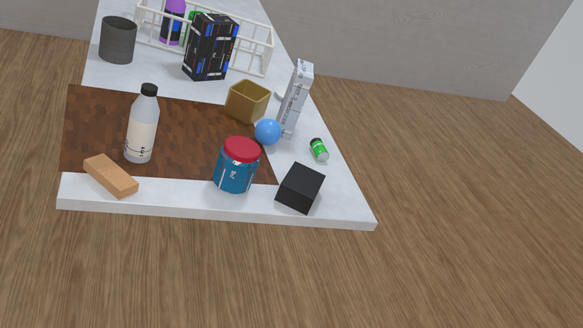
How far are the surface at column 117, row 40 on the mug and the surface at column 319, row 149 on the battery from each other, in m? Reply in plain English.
The distance is about 0.58 metres.
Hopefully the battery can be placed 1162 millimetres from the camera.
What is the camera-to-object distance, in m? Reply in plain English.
1.138 metres, roughly.
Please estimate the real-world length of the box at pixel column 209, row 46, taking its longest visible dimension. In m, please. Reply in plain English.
It's 0.184 metres long.
